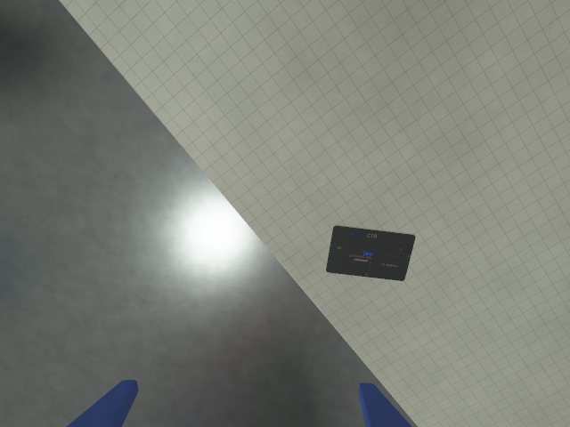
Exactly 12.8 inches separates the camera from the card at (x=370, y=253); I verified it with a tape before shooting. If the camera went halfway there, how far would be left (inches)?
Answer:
6.4 inches
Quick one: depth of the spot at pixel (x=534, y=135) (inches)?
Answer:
11.4 inches
